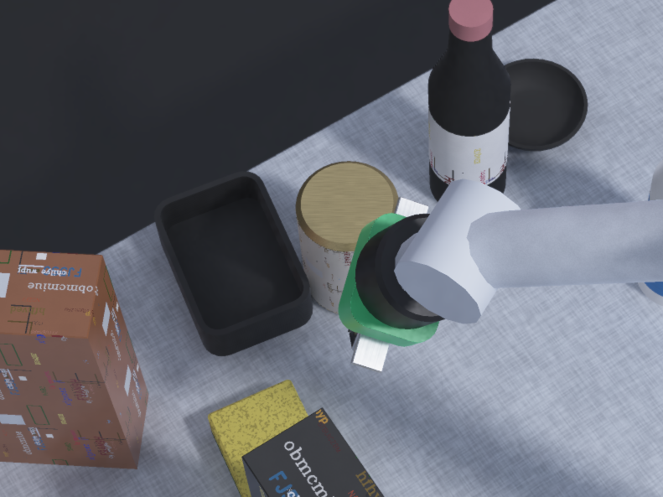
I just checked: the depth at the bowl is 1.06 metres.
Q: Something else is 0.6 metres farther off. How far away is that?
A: It works out to 1.66 metres.
